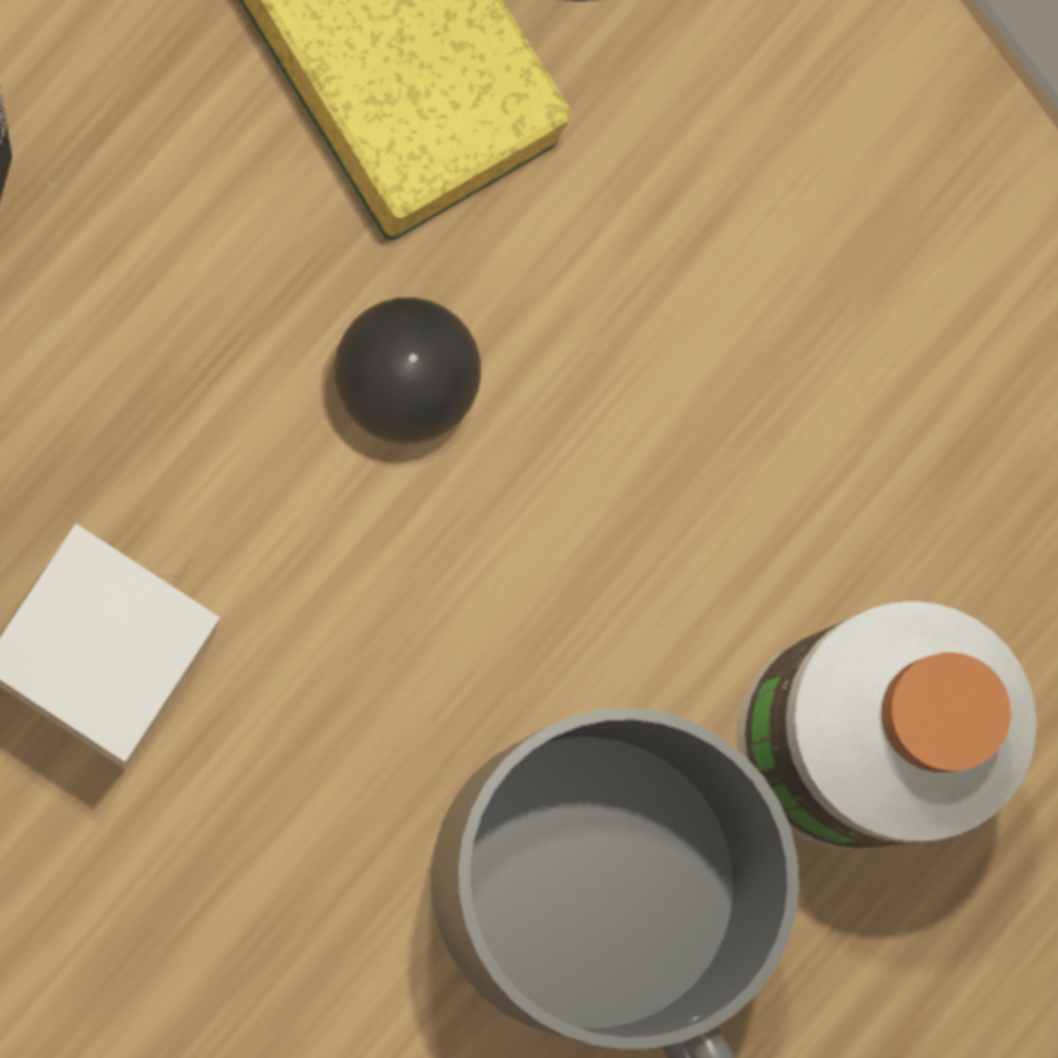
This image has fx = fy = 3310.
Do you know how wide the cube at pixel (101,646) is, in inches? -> 1.9 inches.
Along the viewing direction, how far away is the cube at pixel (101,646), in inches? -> 36.4 inches.
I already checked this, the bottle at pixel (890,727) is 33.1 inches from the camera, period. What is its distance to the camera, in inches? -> 33.1 inches.
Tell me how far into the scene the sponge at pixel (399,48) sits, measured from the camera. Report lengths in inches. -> 37.6 inches.
